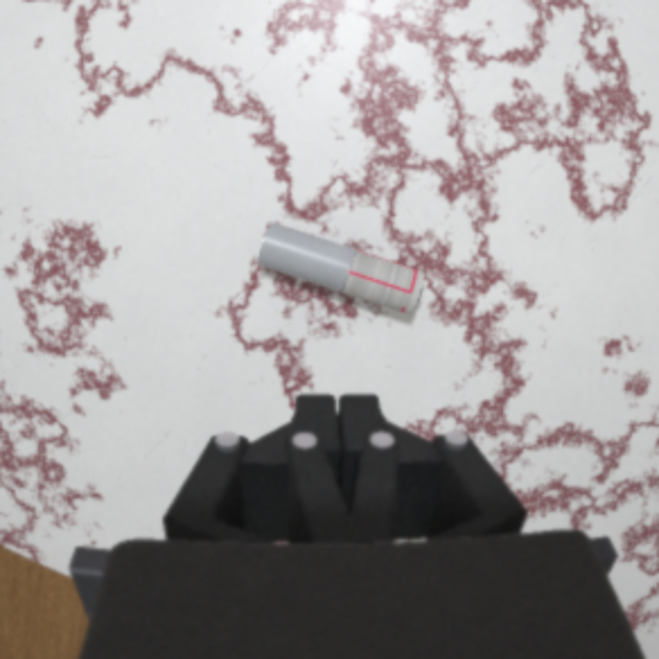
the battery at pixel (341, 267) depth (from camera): 234 mm
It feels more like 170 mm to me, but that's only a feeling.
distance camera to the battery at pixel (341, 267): 234 mm
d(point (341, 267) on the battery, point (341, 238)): 21 mm
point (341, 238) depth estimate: 249 mm
